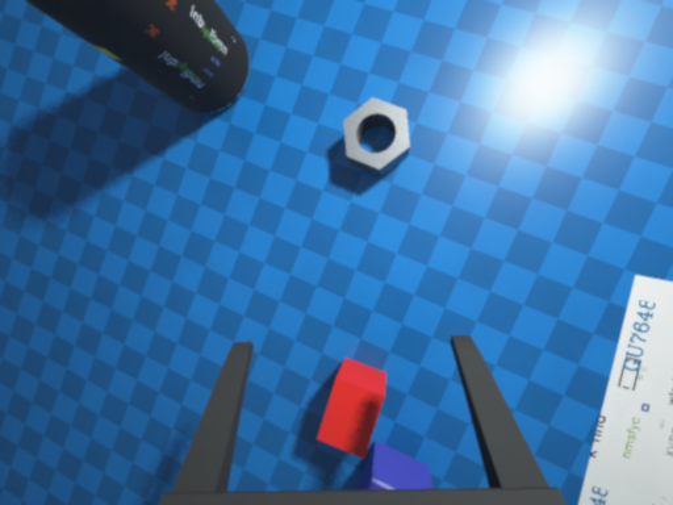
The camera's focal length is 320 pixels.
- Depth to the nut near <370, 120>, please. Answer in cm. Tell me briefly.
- Close to 20.2 centimeters.
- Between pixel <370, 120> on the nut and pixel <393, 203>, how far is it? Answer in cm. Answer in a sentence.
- My estimate is 5.5 centimeters.
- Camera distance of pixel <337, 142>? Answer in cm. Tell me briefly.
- About 21.8 centimeters from the camera.
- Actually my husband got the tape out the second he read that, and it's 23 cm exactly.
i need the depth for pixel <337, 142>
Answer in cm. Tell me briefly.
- 23 centimeters.
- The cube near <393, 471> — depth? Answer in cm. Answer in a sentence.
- It's 20.2 centimeters away.
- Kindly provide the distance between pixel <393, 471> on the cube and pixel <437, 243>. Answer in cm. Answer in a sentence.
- I get 15 centimeters.
